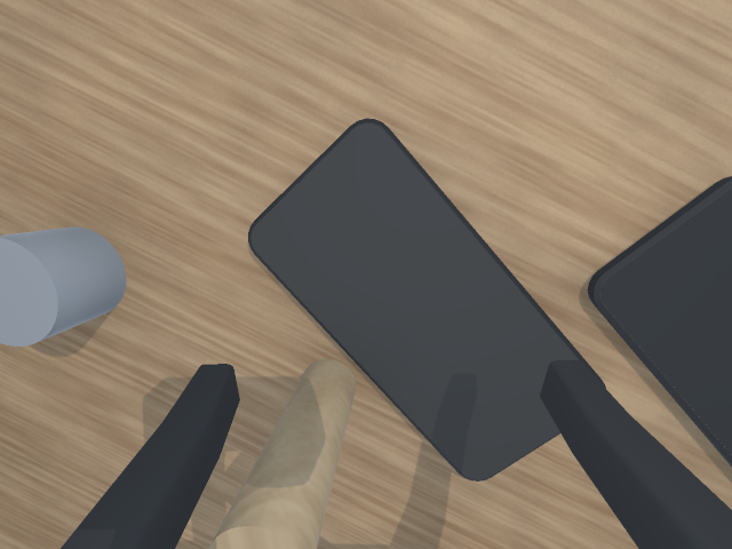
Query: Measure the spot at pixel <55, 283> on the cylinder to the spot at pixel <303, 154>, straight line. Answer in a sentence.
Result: My estimate is 10.4 centimeters.
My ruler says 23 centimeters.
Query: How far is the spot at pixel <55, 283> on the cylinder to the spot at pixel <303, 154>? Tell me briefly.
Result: Straight line: 23 centimeters.
